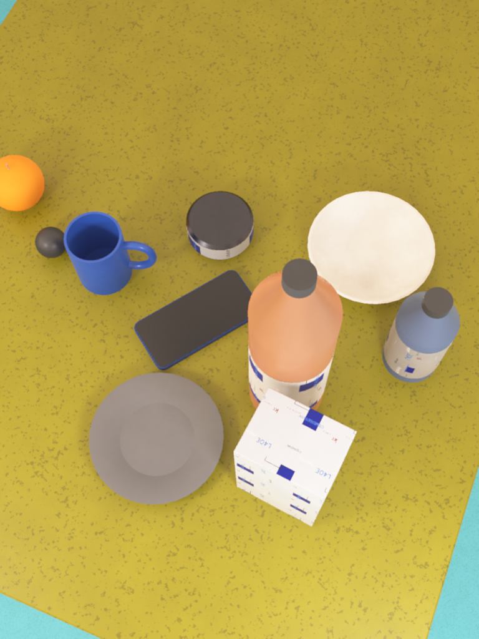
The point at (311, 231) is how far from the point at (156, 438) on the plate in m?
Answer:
roughly 0.316 meters
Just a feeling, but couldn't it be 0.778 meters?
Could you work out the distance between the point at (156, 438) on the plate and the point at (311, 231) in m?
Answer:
roughly 0.316 meters
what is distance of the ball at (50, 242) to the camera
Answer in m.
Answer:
roughly 1.006 meters
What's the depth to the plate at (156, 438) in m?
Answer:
roughly 0.942 meters
